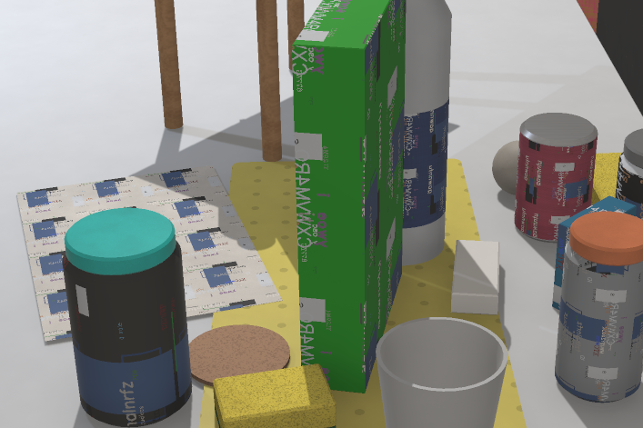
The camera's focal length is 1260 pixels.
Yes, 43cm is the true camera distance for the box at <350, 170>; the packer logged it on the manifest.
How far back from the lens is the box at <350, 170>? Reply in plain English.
No need to estimate: it's 43cm.
